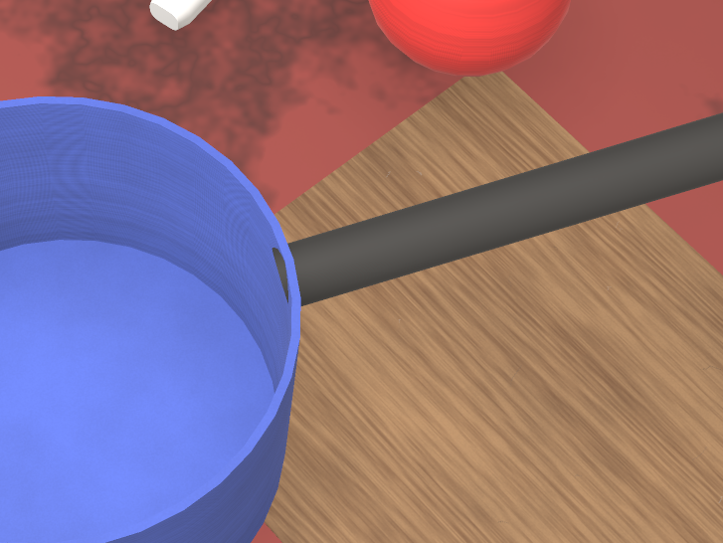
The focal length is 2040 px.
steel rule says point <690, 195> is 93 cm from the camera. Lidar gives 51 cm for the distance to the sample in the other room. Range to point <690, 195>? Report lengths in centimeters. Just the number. 93
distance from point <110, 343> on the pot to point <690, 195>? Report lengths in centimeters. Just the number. 27.1
